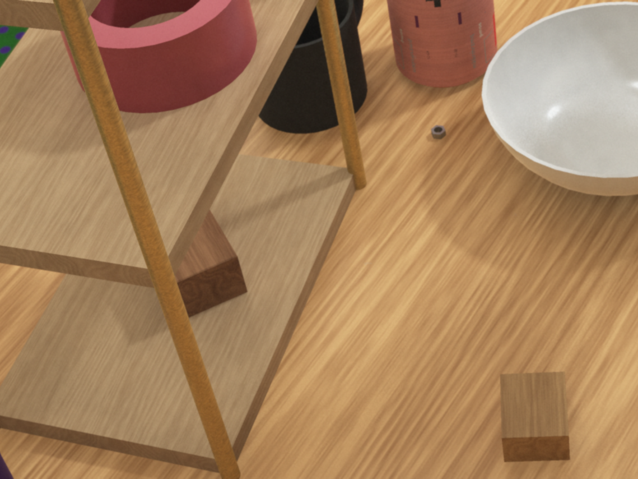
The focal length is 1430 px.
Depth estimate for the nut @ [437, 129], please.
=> 105.4 cm
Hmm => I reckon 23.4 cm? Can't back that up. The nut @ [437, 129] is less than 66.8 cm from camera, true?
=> No
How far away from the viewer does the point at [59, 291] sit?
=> 98 cm
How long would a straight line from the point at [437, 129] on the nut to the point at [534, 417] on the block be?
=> 28.6 cm
